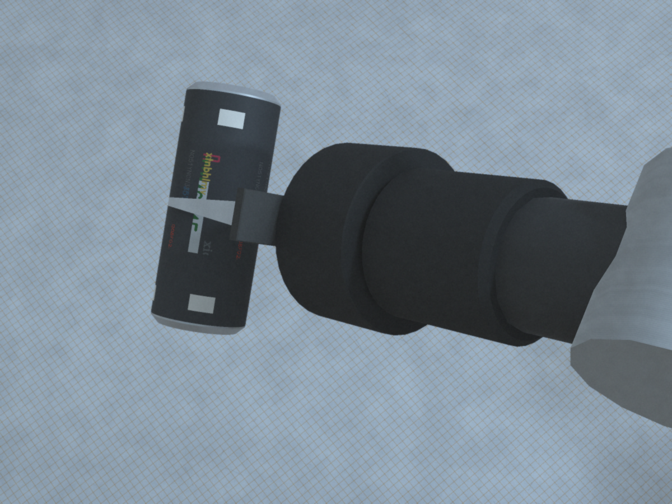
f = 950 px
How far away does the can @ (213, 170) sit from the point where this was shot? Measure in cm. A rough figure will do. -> 51
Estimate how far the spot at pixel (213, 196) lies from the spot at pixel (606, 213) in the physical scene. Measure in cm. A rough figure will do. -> 23
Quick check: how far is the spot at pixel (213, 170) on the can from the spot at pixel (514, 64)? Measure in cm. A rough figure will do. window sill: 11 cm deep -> 125
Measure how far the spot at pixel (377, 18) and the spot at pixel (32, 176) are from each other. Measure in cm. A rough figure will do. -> 66
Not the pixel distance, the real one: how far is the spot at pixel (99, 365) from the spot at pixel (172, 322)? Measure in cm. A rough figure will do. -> 100
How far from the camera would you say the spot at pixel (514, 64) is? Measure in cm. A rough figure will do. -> 166
